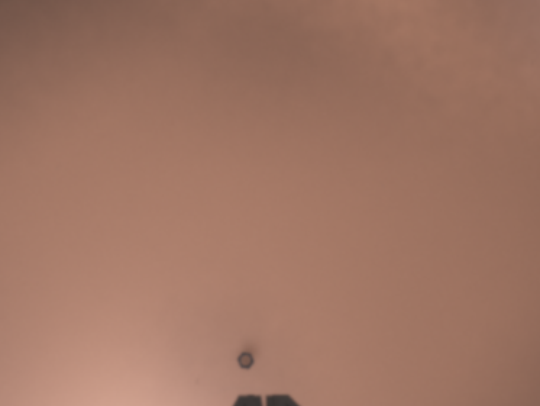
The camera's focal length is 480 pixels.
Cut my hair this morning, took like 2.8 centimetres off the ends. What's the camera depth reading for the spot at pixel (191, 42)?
Approximately 35.9 centimetres

